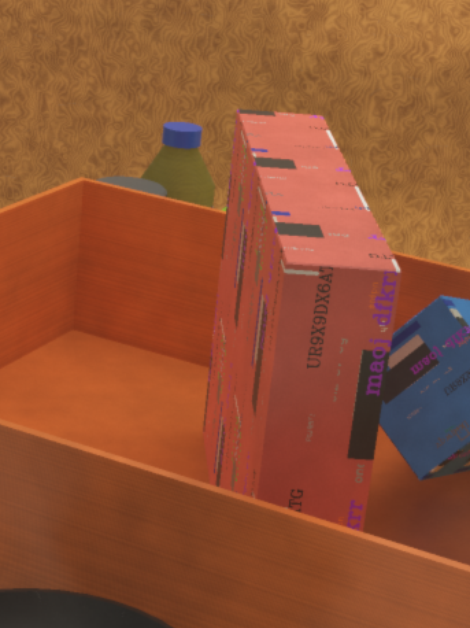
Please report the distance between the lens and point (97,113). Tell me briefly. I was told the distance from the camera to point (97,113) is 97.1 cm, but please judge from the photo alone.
Depth: 151.7 cm.
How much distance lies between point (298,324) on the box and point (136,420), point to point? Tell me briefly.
I get 36.1 cm.
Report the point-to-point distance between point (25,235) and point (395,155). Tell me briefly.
My estimate is 48 cm.
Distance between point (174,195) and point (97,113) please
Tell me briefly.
Straight line: 28.6 cm.
